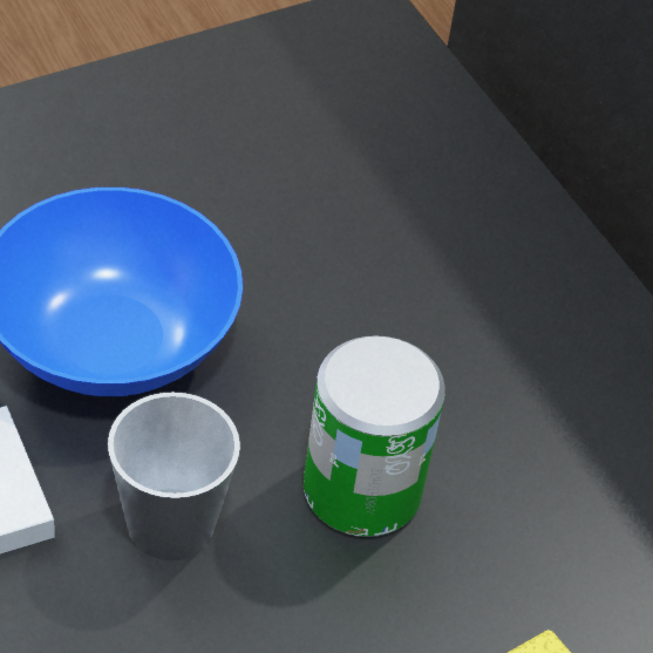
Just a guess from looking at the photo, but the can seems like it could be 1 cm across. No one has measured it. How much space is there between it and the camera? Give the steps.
Actual span: about 7.1 cm
Edge pixels: (311, 424), (432, 448)
Span in the image = sqrt((432 - 311)^2 + (448 - 424)^2) = 123 px
Focal length: about 1790 px
Distance from the camera = focal length * actual span / span in the image = 1790 * 7.1 / 123 = 103.3 cm
